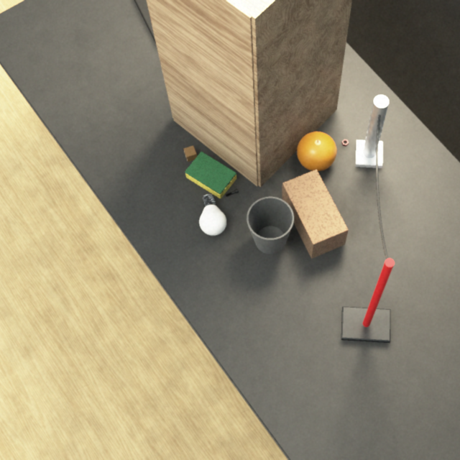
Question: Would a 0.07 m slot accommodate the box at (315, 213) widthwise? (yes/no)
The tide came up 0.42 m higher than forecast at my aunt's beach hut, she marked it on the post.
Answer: no

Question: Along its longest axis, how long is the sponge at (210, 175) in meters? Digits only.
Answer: 0.1

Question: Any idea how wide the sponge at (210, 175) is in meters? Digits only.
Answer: 0.07

